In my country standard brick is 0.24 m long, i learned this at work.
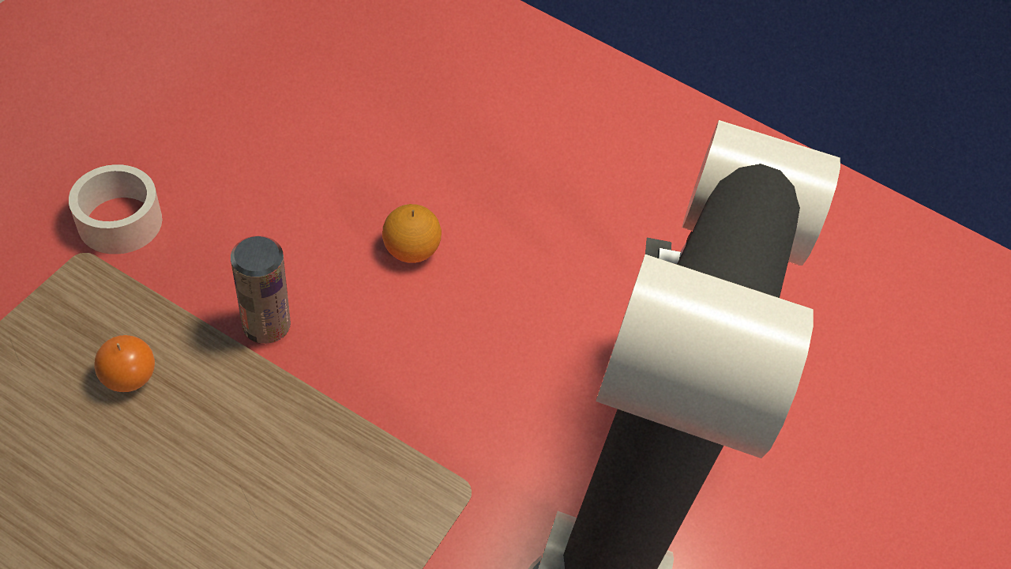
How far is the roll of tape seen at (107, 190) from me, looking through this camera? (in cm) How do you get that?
True size ≈ 9.2 cm
Edges: (74, 219), (157, 199)
Size in pixels = √((157 − 74)² + (219 − 199)²) = 85 px
Focal length ≈ 1070 px
Depth = focal length × true size ÷ size in pixels = 1070 × 9.2 ÷ 85 = 115.8 cm
